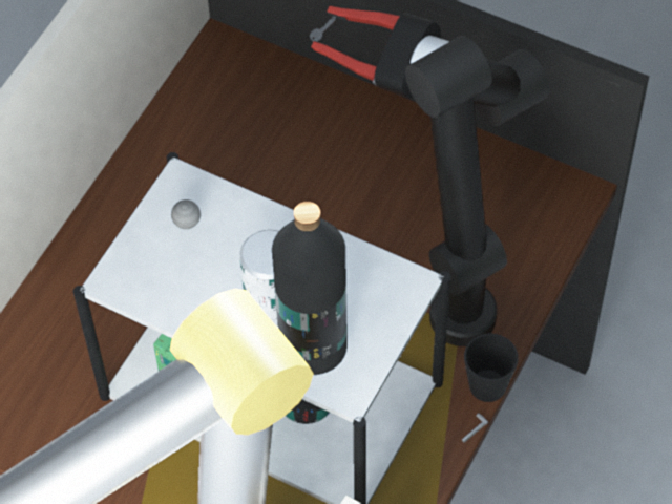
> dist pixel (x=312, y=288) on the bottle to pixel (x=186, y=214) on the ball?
1.1 ft
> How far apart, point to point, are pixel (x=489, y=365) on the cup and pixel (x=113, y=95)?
2.3 ft
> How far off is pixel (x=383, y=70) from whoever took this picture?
8.6 ft
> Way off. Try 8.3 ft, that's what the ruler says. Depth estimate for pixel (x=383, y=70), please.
8.3 ft
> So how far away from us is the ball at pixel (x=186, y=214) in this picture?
8 ft
